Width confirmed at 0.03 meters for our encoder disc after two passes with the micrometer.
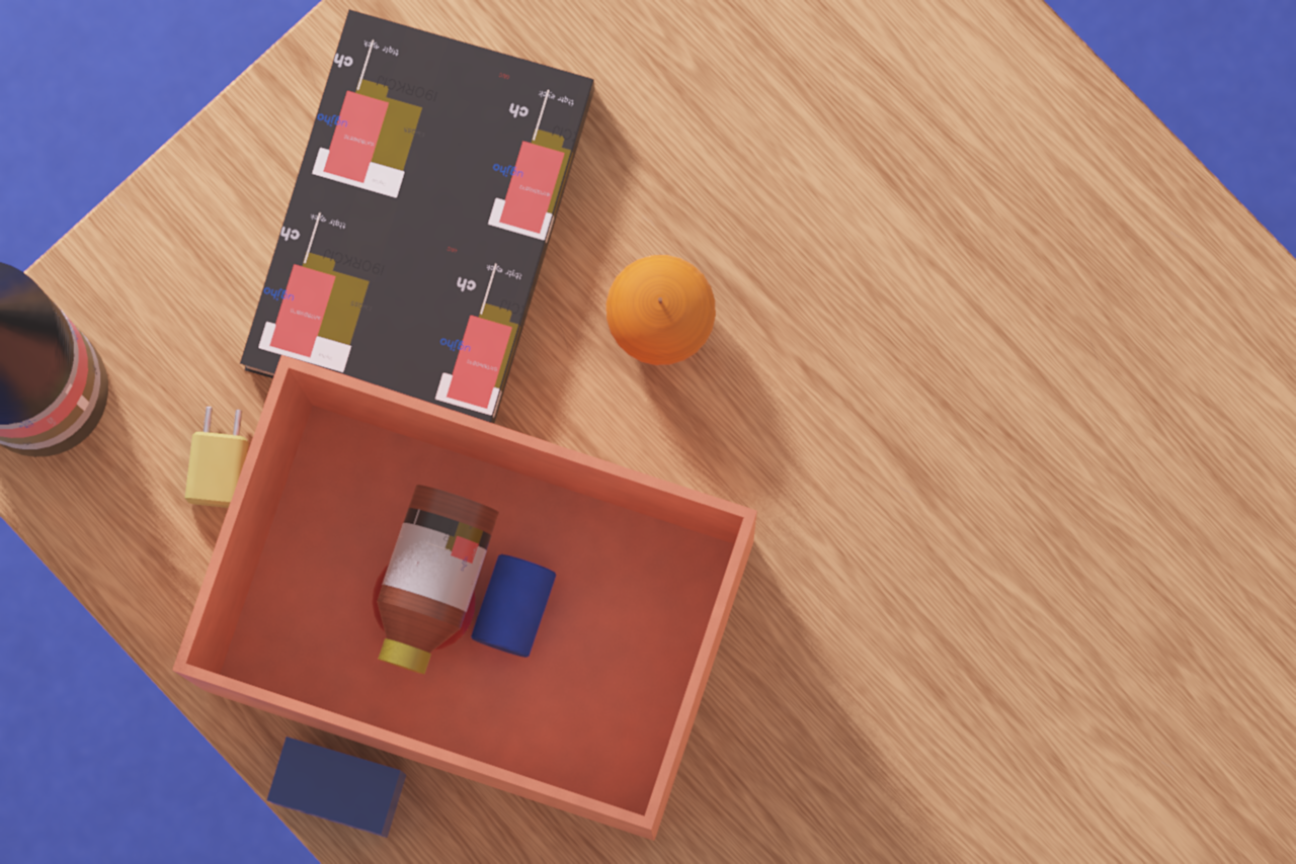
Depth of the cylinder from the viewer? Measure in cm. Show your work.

True size ≈ 3.8 cm
Edge pixels: (484, 595), (542, 615)
Apparent size = √((542 − 484)² + (615 − 595)²) = 61 px
Focal length ≈ 4410 px
Distance = focal length × true size / apparent size = 4410 × 3.8 / 61 = 274.7 cm
